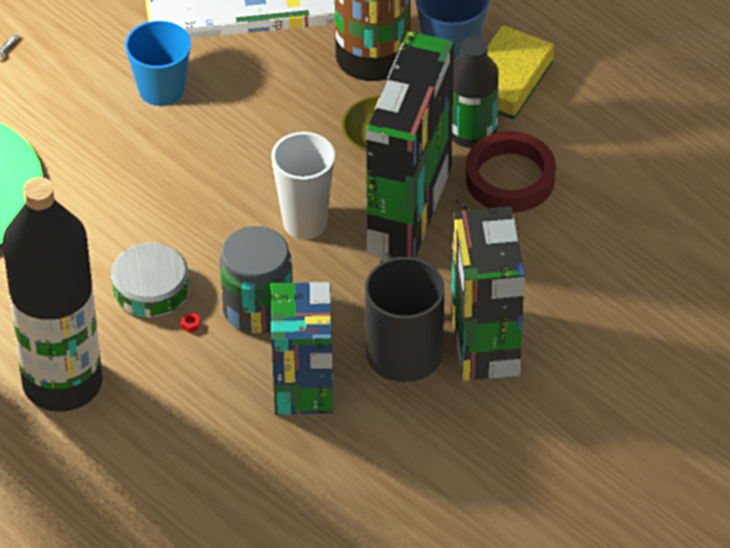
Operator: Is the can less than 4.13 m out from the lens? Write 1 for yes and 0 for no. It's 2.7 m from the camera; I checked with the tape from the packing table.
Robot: 1
